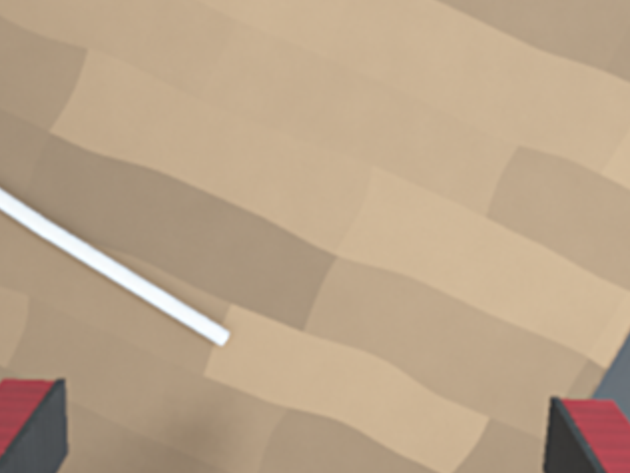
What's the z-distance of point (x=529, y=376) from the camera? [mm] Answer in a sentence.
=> I'd estimate 230 mm.
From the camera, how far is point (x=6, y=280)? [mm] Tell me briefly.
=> Roughly 226 mm.
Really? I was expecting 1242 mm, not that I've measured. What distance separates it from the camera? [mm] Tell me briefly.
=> Estimated at 226 mm.
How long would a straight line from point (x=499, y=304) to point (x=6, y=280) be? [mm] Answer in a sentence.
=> It's about 134 mm.
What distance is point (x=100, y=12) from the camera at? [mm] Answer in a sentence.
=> The depth is 206 mm.
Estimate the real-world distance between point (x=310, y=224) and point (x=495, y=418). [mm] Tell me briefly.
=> Straight line: 76 mm.
